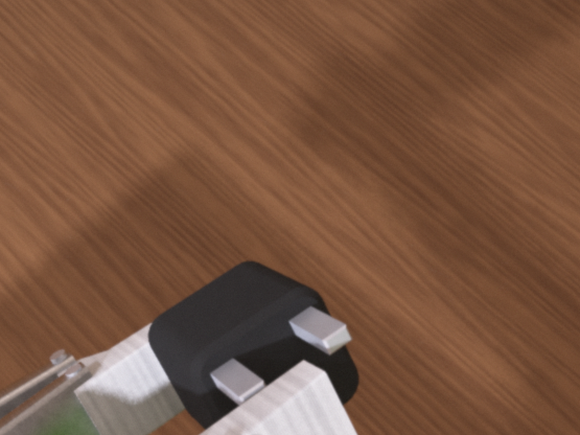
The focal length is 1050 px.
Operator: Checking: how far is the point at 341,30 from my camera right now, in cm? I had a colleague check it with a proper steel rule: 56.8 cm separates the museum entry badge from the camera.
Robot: 148.4
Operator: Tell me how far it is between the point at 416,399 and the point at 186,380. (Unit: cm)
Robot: 102.6
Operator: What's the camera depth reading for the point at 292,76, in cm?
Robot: 144.2
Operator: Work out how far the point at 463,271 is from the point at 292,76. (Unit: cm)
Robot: 35.6
